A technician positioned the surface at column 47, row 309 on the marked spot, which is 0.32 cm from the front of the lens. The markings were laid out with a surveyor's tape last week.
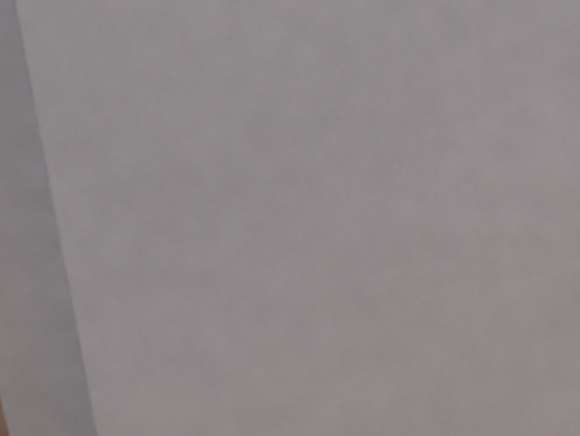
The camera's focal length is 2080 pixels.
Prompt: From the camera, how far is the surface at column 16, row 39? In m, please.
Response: 0.274m

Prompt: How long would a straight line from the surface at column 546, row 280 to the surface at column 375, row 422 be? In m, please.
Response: 0.045m

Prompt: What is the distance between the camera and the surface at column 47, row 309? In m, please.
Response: I think there's been a mix-up: it looks like 0.323m, not 0.32 cm.

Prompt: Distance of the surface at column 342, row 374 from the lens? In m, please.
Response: 0.348m

